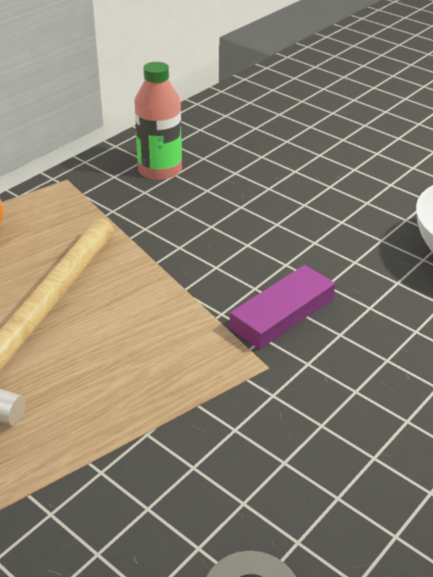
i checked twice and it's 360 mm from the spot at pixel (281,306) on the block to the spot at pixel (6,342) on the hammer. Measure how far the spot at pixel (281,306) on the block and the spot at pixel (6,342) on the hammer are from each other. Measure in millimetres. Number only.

360

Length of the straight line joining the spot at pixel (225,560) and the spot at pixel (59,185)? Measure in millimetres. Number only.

766

